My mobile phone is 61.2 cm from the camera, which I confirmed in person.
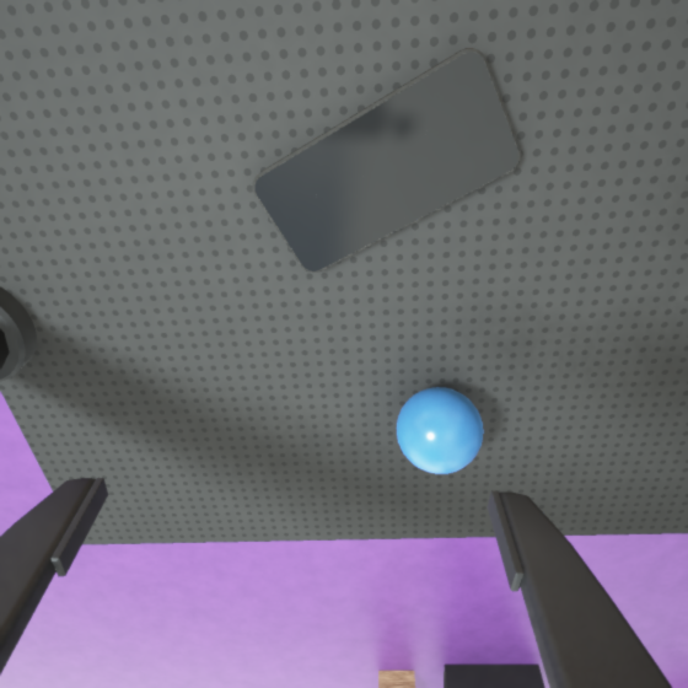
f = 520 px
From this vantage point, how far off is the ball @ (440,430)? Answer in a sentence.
Measured from the camera, the ball @ (440,430) is 37.5 cm away.
